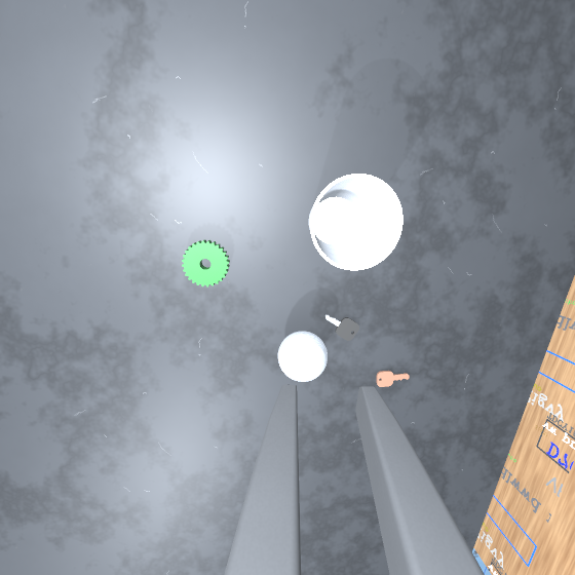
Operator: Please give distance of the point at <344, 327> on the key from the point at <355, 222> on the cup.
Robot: 12.5 centimeters
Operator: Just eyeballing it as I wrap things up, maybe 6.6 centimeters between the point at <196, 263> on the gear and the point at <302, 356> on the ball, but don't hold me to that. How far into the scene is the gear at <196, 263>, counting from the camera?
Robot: 35.3 centimeters
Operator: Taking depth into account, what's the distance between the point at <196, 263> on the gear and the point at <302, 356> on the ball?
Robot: 15.1 centimeters
